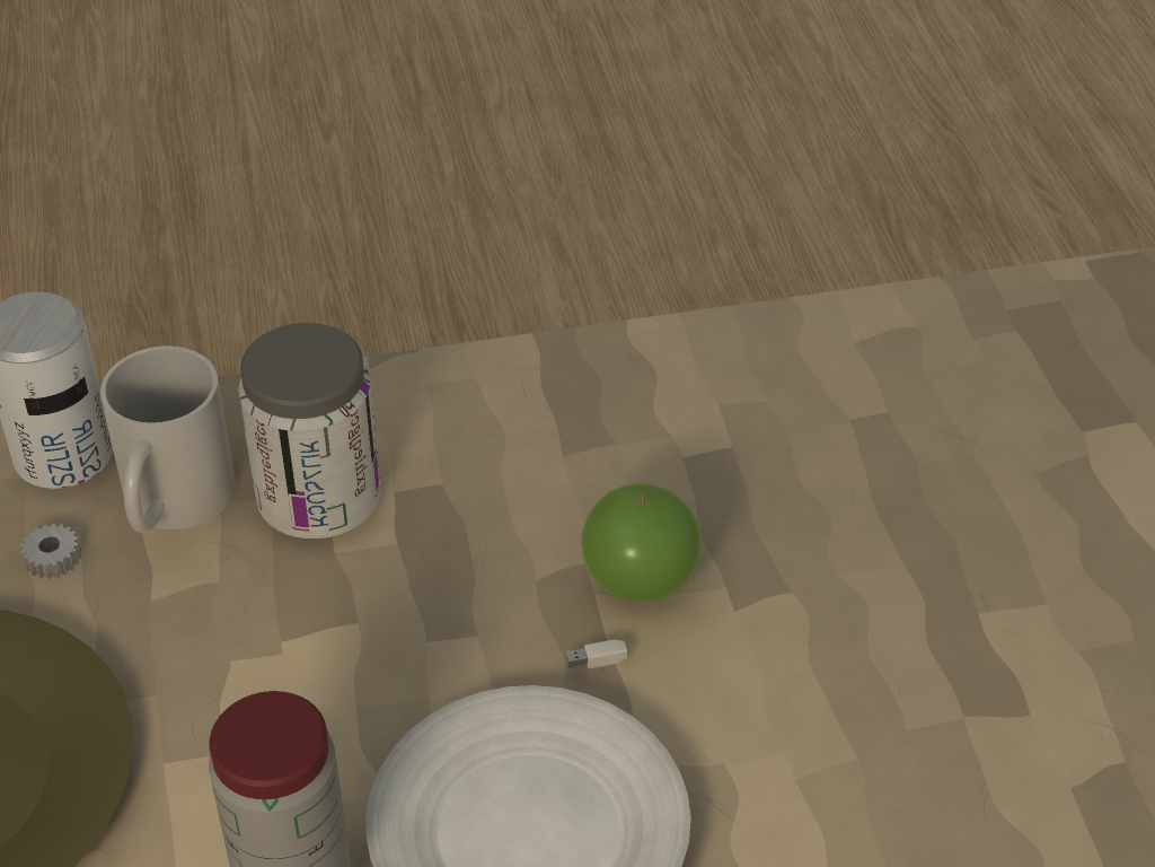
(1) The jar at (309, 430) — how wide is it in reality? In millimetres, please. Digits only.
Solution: 79
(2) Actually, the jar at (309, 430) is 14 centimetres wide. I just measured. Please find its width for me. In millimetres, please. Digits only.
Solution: 140
